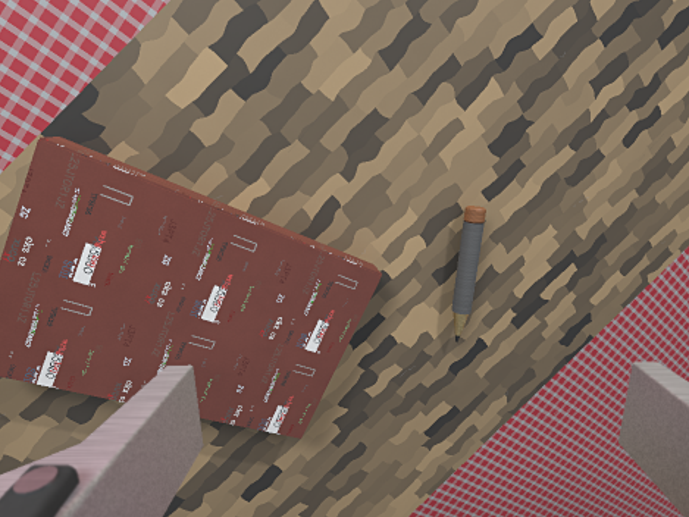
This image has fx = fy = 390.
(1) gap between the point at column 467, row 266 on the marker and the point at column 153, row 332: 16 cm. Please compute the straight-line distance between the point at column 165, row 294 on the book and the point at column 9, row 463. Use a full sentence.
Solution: The direct distance between the point at column 165, row 294 on the book and the point at column 9, row 463 works out to 12.5 cm.
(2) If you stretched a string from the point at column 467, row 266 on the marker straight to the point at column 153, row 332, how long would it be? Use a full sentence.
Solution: Between the point at column 467, row 266 on the marker and the point at column 153, row 332, the distance is 16 cm.
